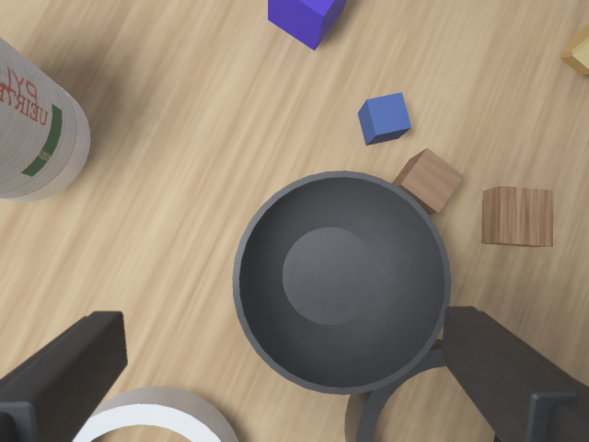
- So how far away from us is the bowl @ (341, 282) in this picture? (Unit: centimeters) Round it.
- 21 cm
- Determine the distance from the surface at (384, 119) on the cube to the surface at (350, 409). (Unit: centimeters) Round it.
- 15 cm
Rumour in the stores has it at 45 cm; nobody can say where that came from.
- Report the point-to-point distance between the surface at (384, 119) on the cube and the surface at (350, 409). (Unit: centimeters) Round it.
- 15 cm
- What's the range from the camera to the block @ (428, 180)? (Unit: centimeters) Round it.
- 19 cm
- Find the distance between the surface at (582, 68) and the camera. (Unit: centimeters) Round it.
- 22 cm
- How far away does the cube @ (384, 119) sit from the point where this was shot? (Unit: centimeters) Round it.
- 20 cm
